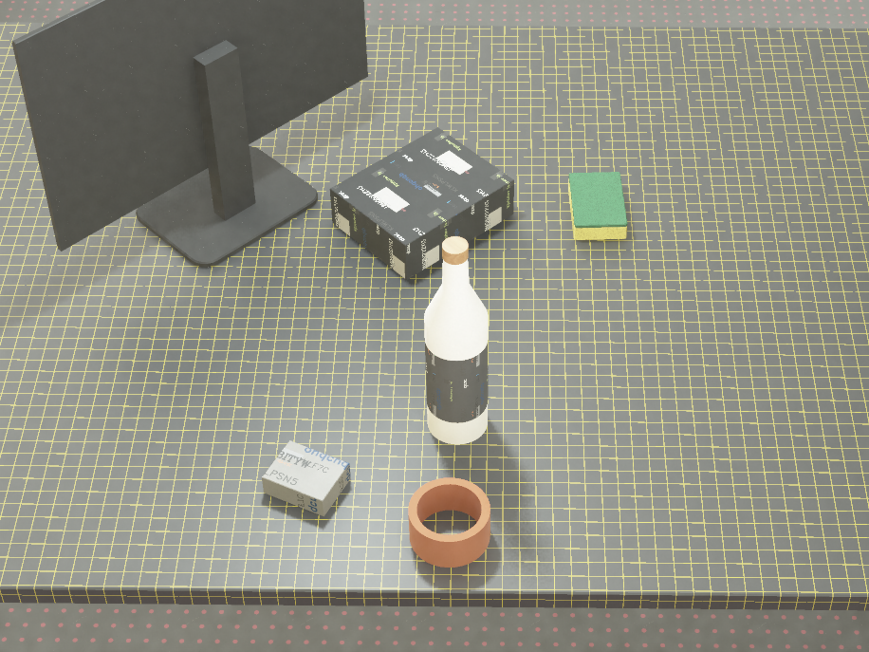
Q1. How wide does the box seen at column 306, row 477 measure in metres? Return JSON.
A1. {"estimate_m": 0.09}

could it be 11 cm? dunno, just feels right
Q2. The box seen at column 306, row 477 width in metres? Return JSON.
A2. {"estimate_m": 0.09}

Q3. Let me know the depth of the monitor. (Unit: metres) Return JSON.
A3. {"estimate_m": 2.37}

